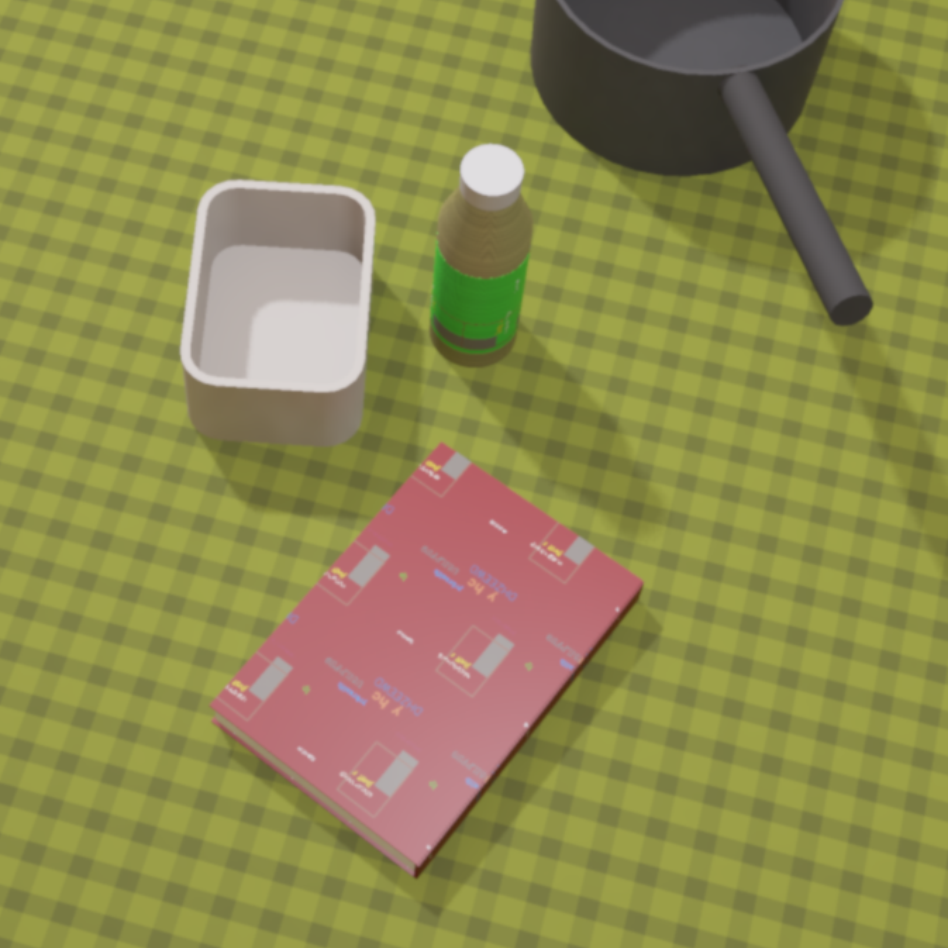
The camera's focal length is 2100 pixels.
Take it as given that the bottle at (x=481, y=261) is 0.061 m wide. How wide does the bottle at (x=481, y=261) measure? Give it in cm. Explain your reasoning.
True size ≈ 6.1 cm (as stated)
So the width is 6.1 cm.
